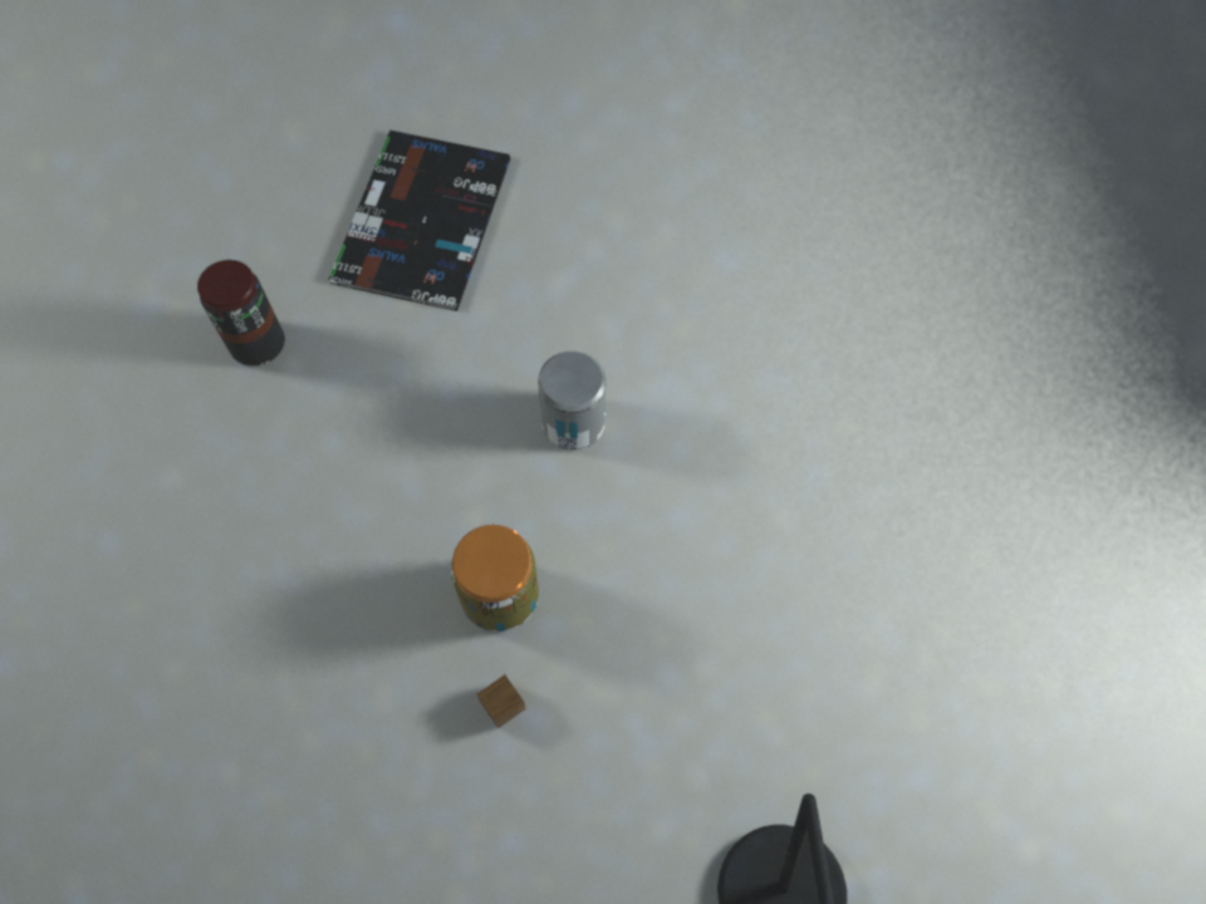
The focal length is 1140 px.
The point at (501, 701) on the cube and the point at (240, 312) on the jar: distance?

Around 51.3 centimeters.

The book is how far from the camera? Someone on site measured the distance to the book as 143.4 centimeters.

Depth: 143.4 centimeters.

